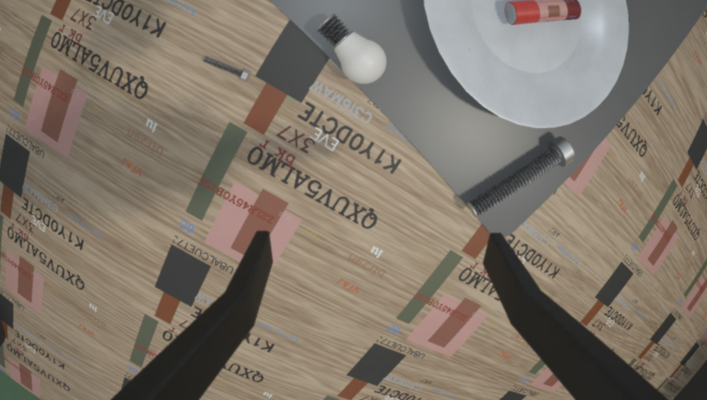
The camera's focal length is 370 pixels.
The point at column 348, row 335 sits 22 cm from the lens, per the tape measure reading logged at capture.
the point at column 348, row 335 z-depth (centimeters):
22
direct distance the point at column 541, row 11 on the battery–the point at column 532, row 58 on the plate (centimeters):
3
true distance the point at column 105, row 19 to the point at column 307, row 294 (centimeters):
19
